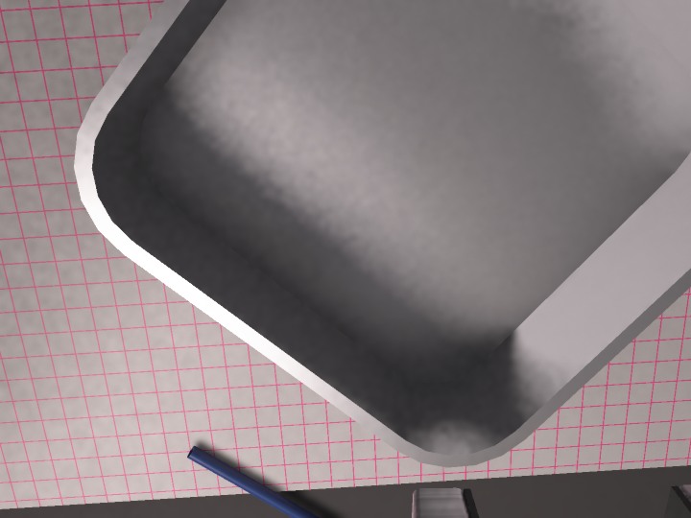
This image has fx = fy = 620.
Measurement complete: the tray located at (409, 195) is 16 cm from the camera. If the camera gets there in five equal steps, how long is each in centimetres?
3.2
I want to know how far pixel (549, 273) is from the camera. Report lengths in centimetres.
16.8
